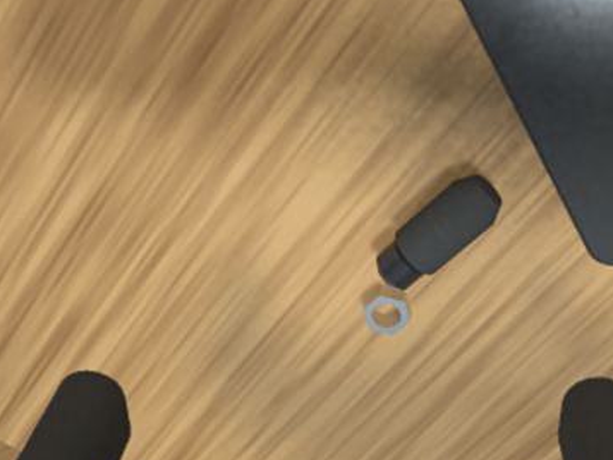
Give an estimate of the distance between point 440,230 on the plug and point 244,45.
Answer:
3.5 in
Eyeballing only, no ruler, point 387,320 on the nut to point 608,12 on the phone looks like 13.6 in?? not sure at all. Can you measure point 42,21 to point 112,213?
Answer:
2.8 in
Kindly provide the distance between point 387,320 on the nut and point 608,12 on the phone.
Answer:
5.4 in
